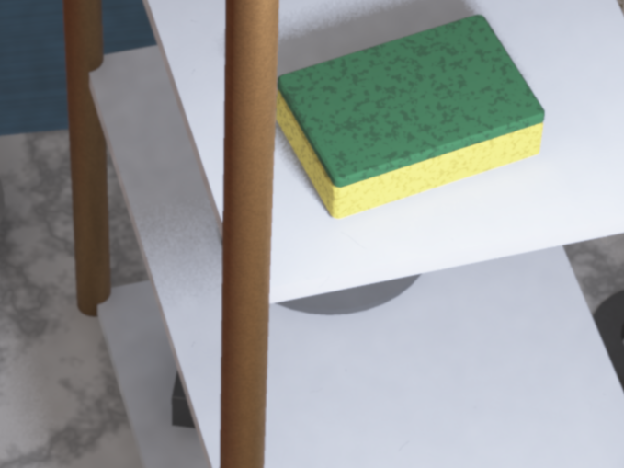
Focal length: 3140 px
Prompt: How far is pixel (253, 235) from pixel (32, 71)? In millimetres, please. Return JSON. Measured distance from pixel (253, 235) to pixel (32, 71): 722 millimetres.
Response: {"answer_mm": 722}

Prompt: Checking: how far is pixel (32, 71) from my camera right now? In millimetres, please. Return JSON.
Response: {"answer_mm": 1569}

